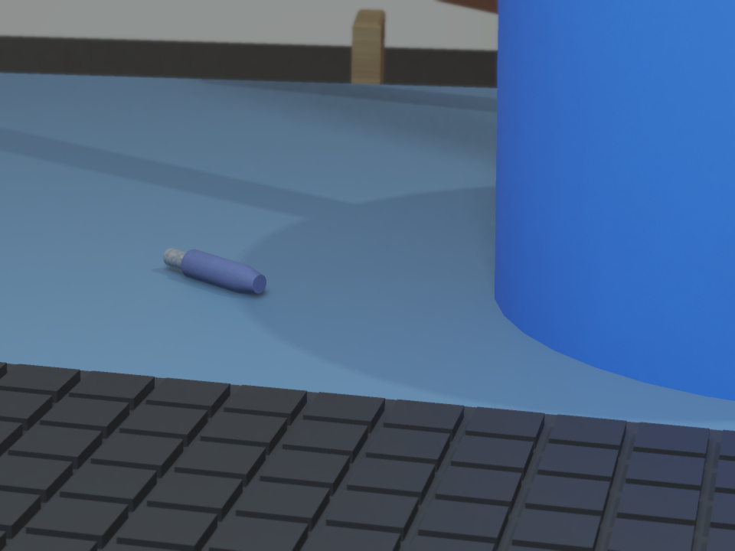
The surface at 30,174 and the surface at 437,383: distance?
~26.4 cm

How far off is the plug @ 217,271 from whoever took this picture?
It's about 61.4 cm away.

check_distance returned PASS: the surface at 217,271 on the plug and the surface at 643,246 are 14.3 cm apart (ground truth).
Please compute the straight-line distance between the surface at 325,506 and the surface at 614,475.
I get 6.6 cm.

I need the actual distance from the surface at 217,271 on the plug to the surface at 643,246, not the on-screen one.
It's 14.3 cm, as stated.

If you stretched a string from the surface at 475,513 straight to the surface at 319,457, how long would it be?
Straight line: 4.4 cm.

